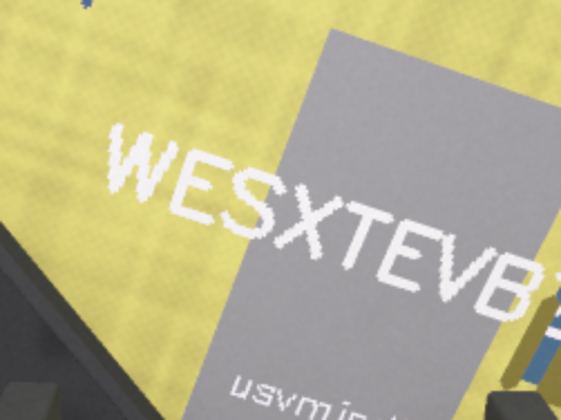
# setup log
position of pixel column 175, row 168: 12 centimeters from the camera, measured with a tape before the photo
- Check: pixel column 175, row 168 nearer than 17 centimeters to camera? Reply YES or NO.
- YES
